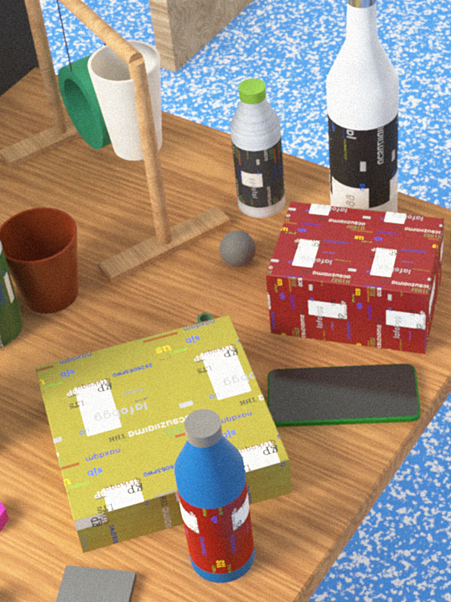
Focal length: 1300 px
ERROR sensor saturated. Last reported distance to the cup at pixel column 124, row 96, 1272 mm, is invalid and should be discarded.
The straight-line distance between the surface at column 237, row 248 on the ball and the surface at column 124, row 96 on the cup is 215 mm.
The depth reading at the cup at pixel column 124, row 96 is 1327 mm.
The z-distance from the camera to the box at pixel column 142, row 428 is 1234 mm.
